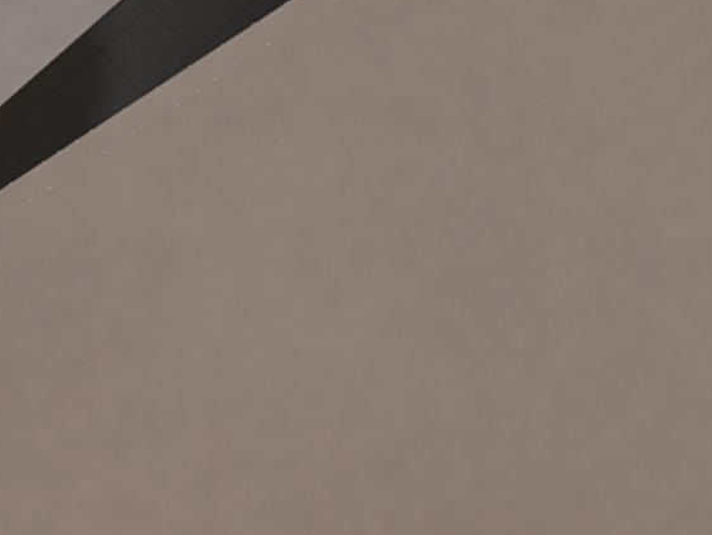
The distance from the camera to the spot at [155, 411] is 53.8cm.
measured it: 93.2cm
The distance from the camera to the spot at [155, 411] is 93.2cm.
